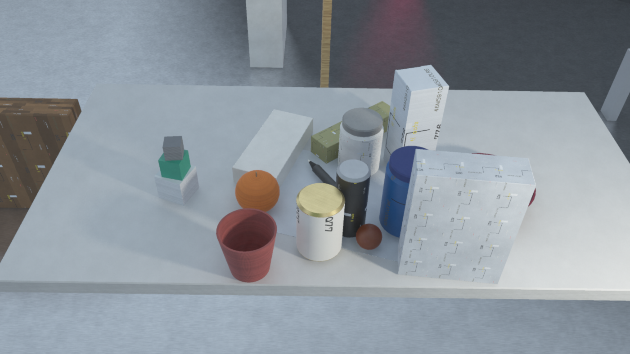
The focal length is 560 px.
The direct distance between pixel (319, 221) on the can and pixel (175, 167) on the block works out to 27.8 centimeters.
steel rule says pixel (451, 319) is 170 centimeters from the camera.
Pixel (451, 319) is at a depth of 170 centimeters.
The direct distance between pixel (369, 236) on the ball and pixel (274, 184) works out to 17.4 centimeters.
